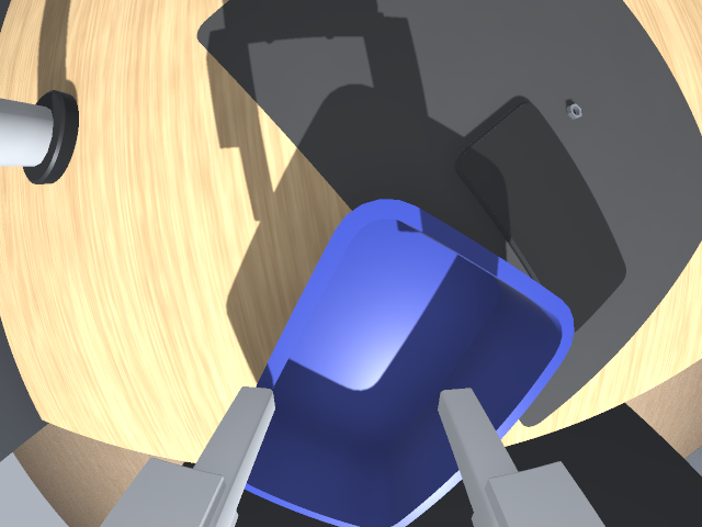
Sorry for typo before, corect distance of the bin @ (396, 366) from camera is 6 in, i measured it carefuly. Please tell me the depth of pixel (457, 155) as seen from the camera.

Depth: 5.1 in.

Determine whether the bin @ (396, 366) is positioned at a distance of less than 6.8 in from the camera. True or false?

true

